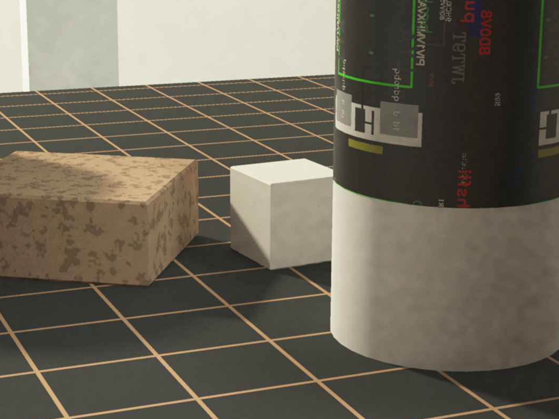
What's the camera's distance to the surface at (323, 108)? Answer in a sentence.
The surface at (323, 108) has a depth from the camera of 664 millimetres.

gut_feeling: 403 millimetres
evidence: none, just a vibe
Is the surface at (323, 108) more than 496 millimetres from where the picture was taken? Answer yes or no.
Yes.

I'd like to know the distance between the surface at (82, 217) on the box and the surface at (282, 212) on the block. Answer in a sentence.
Measured in 3D, the distance from the surface at (82, 217) on the box to the surface at (282, 212) on the block is 58 millimetres.

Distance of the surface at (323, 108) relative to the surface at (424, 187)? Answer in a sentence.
The 3D distance between the surface at (424, 187) and the surface at (323, 108) comes to 354 millimetres.

